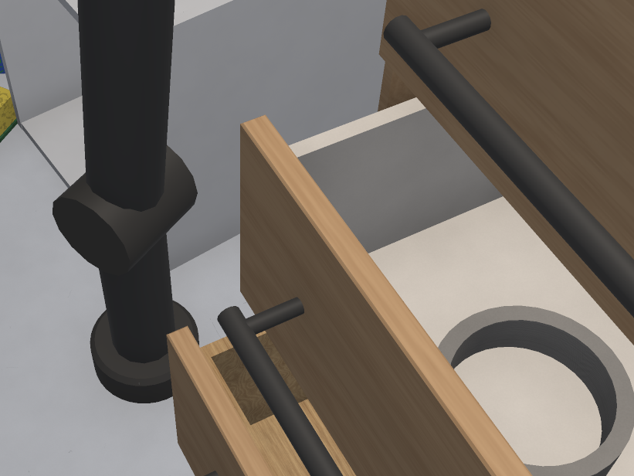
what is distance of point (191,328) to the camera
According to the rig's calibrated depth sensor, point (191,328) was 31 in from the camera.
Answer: That's 31 in.
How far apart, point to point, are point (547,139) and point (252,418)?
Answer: Straight line: 12.5 in.
